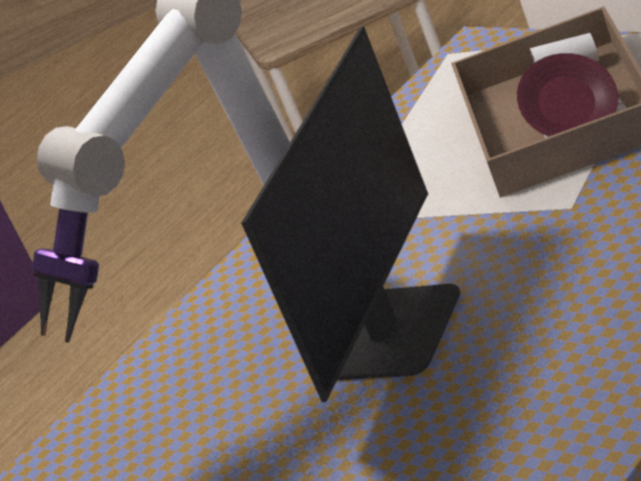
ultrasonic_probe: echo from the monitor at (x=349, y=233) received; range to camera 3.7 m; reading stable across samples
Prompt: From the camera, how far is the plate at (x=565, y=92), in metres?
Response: 4.29

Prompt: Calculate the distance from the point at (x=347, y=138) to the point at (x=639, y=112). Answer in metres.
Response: 0.75

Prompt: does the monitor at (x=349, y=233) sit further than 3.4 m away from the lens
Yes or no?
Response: Yes.

